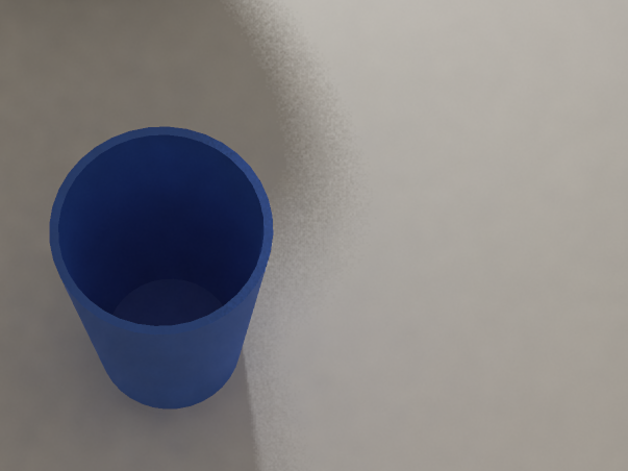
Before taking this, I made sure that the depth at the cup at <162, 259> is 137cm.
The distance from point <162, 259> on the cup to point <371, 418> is 12cm.
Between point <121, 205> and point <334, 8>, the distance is 19cm.
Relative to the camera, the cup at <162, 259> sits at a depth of 137cm.
